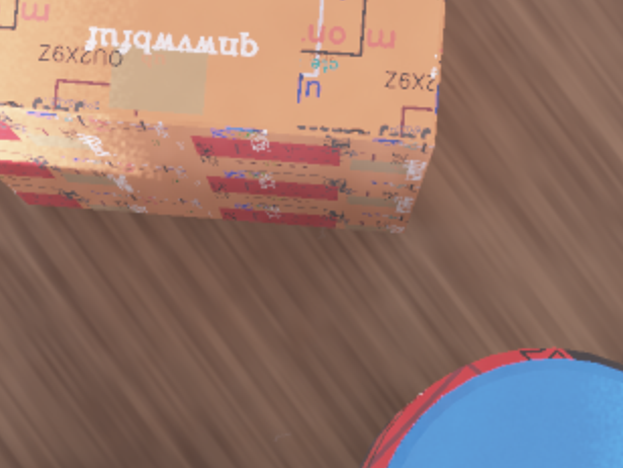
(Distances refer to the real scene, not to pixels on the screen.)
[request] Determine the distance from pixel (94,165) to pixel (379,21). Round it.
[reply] Roughly 3 inches in a straight line.
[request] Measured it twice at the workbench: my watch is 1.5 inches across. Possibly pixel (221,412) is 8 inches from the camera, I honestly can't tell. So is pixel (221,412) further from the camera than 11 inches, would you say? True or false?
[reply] true
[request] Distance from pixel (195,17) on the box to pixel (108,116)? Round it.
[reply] Somewhere around 1 inch.
